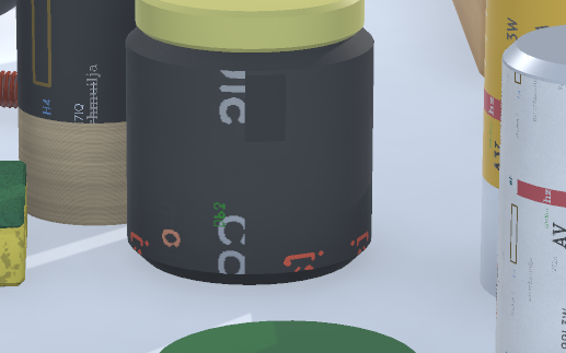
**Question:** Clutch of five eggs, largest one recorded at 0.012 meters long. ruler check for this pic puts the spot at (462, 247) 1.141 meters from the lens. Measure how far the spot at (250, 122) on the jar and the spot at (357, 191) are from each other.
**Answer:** 0.054 meters

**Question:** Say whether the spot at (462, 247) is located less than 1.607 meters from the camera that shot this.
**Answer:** yes

